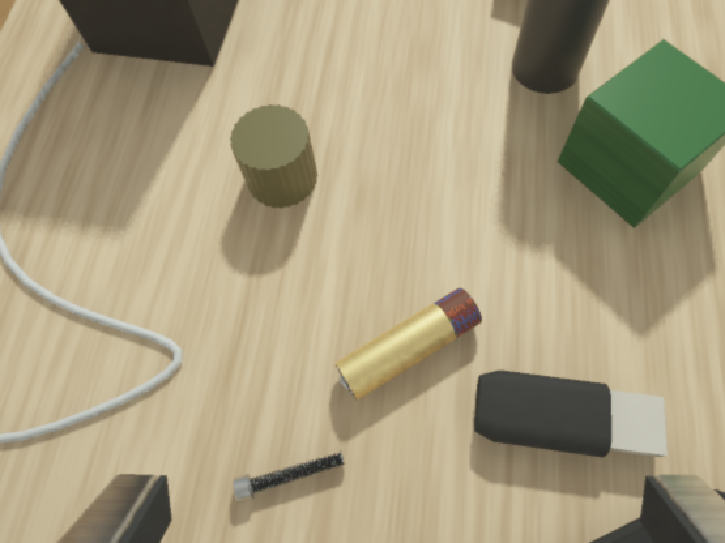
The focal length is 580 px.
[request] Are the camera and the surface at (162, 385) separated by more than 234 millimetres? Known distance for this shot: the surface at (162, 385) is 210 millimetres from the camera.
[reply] no
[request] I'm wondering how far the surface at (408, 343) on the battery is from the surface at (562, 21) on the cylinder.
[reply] 134 millimetres
